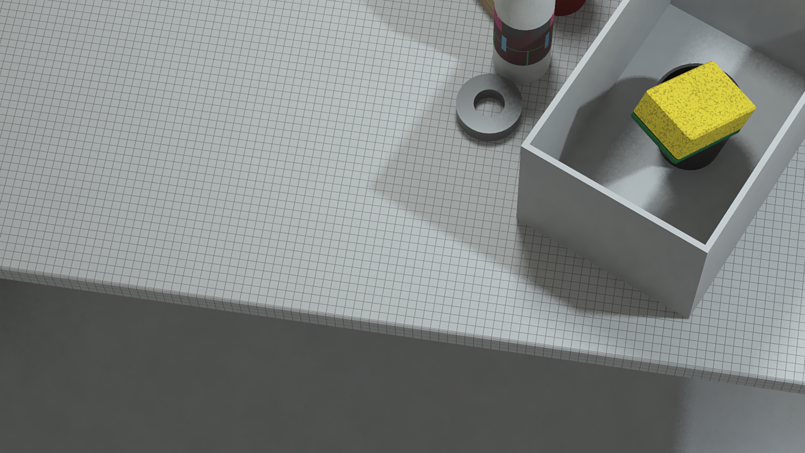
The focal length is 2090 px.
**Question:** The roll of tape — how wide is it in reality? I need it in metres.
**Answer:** Around 0.07 m.

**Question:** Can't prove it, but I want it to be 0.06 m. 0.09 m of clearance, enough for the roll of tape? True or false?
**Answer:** True.

